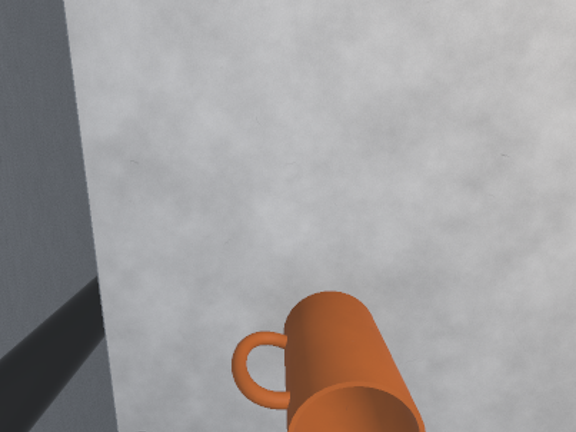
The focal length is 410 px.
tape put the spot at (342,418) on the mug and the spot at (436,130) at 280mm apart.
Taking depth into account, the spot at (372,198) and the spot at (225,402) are 280mm apart.
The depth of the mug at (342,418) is 375mm.
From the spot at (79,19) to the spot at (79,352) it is 643mm.
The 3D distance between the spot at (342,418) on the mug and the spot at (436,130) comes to 280mm.
